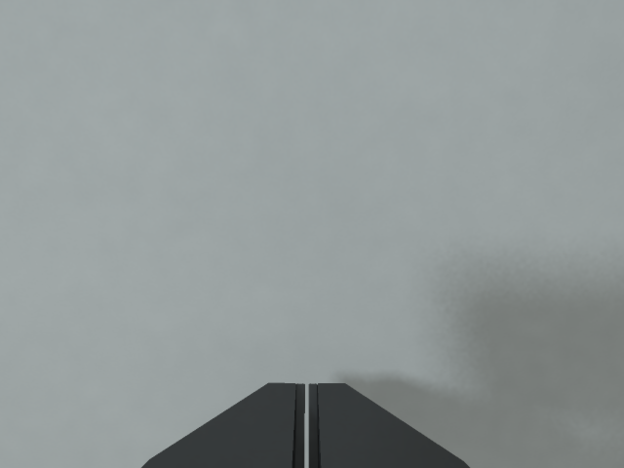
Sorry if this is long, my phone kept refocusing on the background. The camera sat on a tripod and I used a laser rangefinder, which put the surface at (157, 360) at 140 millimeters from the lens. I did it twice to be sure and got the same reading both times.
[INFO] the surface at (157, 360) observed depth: 140 millimeters
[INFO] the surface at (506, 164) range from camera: 113 millimeters
